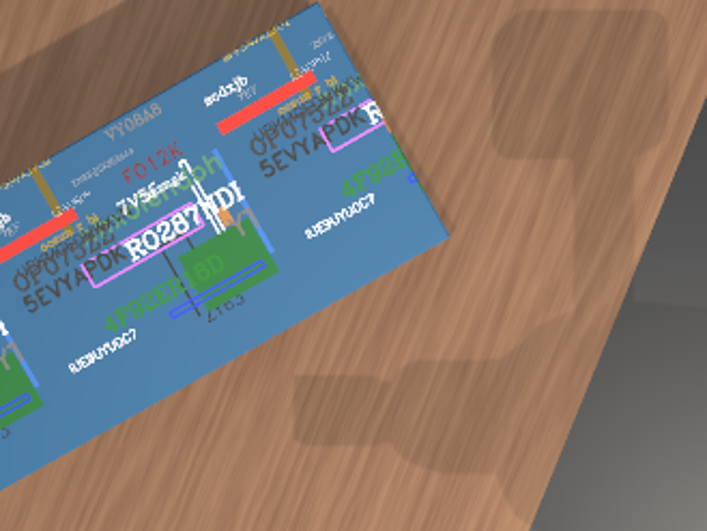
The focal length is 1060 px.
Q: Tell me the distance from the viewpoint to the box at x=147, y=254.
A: ~0.371 m
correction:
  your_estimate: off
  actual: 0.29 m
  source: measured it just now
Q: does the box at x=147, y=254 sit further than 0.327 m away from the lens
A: nope
